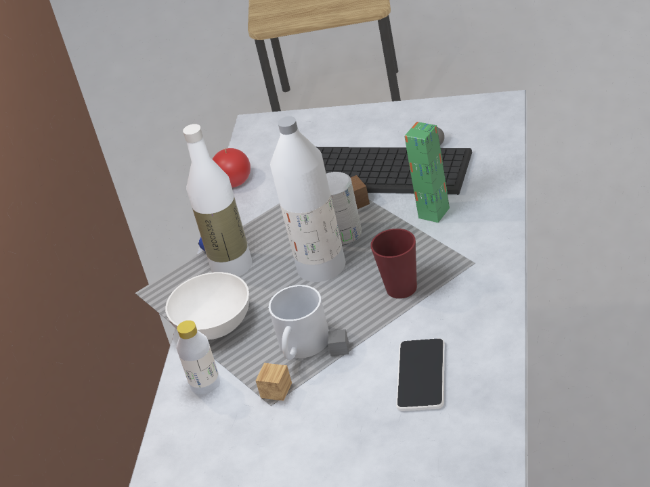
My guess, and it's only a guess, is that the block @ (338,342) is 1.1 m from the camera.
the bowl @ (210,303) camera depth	2.3 m.
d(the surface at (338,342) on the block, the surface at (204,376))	0.22 m.
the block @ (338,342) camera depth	2.13 m.
